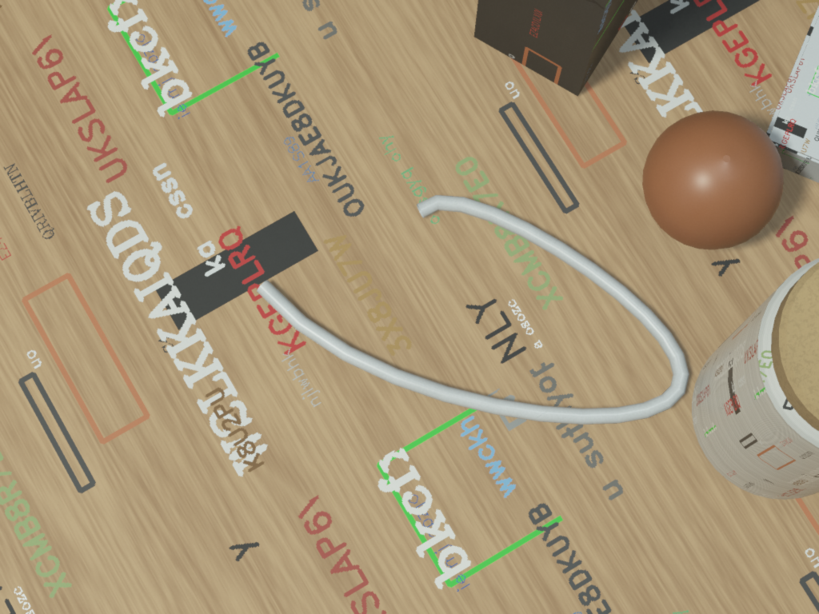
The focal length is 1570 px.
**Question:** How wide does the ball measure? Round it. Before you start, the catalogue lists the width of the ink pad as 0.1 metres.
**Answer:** Around 0.05 metres across.

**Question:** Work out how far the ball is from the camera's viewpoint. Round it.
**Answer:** 0.62 metres.

